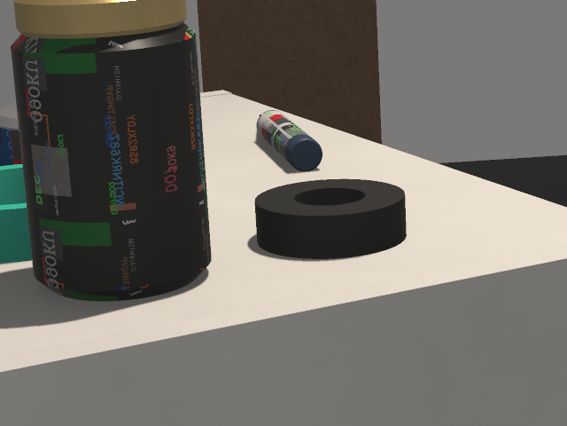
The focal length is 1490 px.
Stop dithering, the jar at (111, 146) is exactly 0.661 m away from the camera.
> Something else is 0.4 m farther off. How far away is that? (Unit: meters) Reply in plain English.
That would be 1.061 m.
